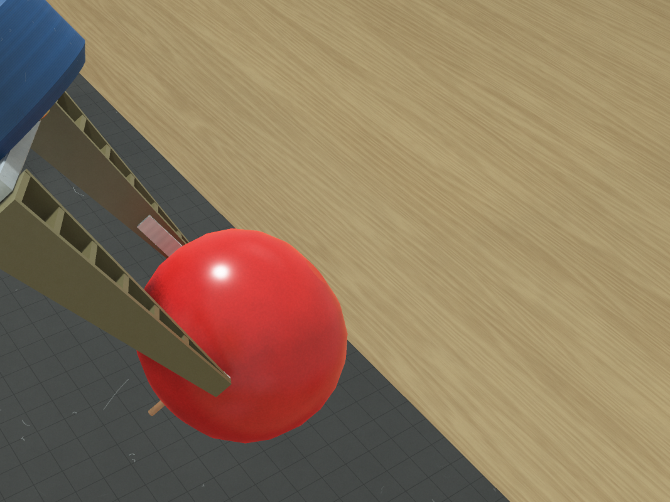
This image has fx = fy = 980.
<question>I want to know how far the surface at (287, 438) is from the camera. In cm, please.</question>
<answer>54.9 centimeters</answer>
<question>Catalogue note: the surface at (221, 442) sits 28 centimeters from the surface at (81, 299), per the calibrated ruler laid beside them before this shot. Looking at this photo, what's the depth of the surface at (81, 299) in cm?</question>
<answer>27.4 centimeters</answer>
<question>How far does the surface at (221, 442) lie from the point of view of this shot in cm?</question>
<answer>53.8 centimeters</answer>
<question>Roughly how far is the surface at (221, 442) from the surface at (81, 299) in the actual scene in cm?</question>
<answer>28 centimeters</answer>
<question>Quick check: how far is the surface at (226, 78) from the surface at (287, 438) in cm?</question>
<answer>214.7 centimeters</answer>
